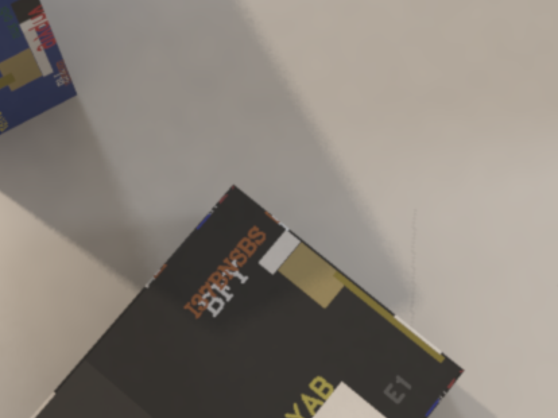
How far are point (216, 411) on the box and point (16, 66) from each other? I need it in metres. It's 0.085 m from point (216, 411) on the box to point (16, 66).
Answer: 0.085 m
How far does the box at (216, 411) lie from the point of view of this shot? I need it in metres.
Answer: around 0.217 m
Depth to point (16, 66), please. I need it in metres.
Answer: around 0.229 m
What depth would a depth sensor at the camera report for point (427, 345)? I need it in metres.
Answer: around 0.223 m
